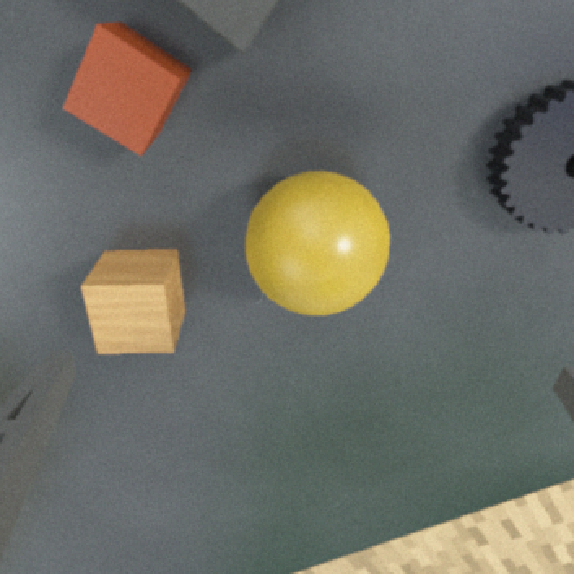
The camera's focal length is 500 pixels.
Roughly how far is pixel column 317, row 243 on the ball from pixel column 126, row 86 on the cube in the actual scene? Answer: approximately 3.3 inches
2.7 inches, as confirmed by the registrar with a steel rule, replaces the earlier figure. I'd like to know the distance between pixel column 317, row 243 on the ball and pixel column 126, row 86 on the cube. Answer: 2.7 inches
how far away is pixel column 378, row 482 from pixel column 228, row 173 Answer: approximately 6.8 inches
